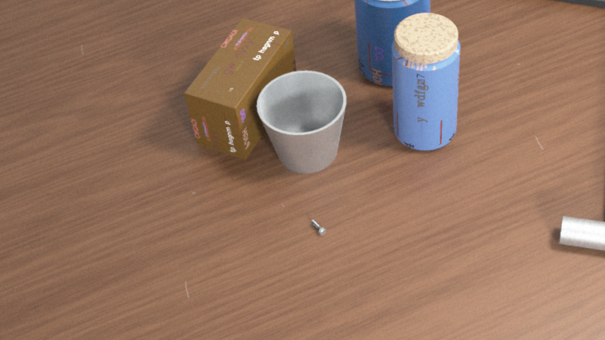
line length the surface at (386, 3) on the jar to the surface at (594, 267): 0.332 metres.
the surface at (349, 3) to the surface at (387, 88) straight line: 0.159 metres.
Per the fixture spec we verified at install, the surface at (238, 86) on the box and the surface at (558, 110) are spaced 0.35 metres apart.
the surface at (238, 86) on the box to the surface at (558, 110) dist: 0.35 metres.
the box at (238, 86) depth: 0.981 metres.
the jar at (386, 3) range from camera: 0.981 metres.
